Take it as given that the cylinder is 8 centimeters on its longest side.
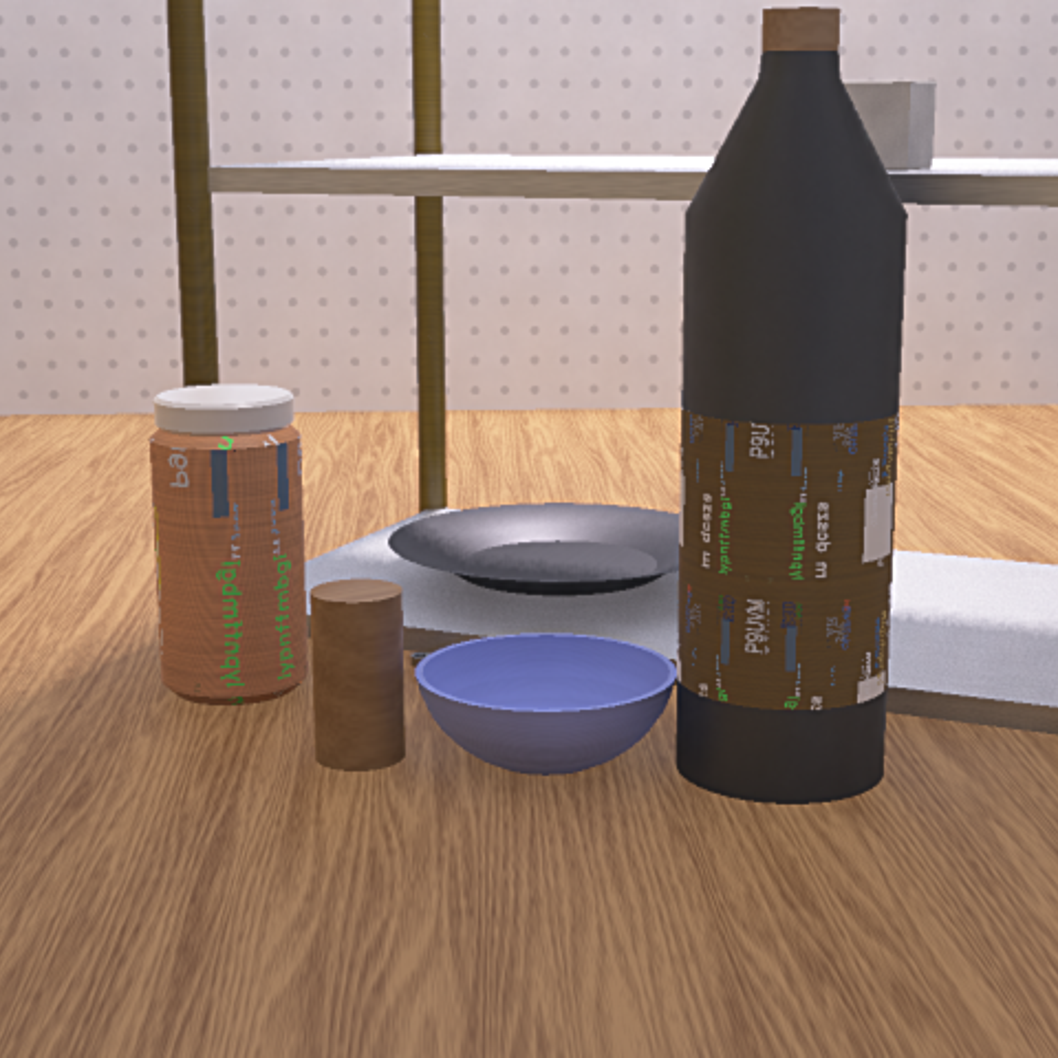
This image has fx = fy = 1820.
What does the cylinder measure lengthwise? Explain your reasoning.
Actual size: about 8.0 cm (from the question)
No estimate is needed, so the answer is 8.0 cm.
